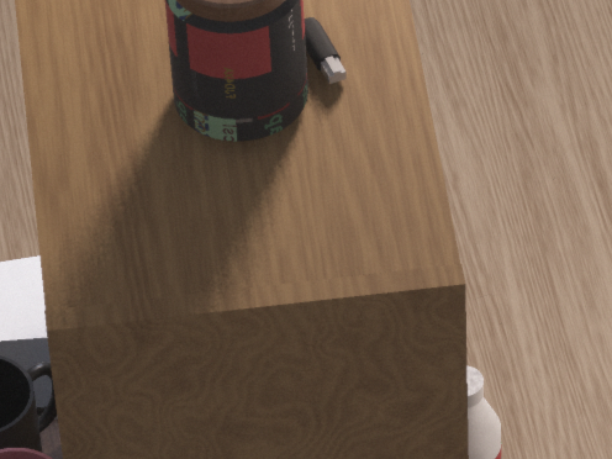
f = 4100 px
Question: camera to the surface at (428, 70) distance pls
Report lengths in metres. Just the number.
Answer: 4.35

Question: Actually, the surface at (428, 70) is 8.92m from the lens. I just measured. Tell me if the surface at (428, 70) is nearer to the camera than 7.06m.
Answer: No

